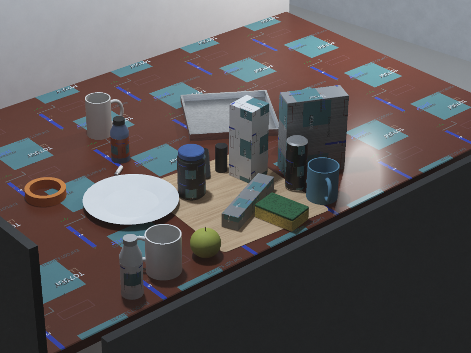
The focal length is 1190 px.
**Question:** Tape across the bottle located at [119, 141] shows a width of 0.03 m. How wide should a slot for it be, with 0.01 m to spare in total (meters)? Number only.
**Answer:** 0.04

